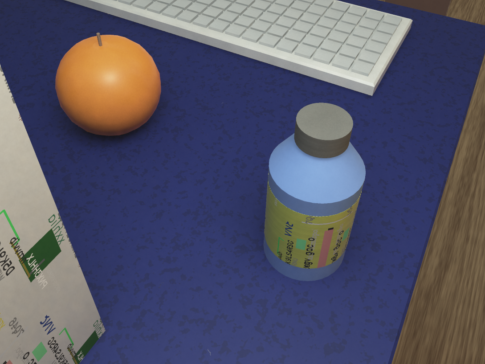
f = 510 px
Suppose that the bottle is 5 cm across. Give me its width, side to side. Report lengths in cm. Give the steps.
Real size = 5.0 cm (your figure)
No estimate is needed, so the answer is 5.0 cm.
